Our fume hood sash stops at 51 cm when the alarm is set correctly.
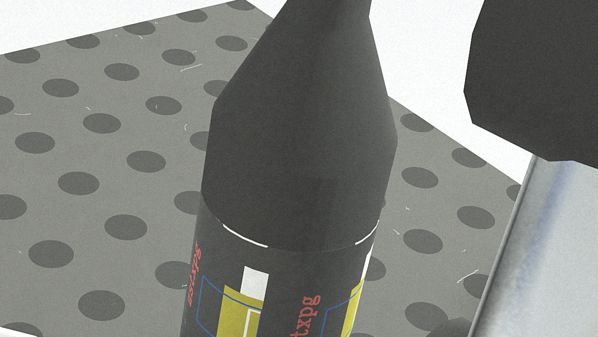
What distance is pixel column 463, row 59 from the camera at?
Measured from the camera, pixel column 463, row 59 is 262.5 cm away.
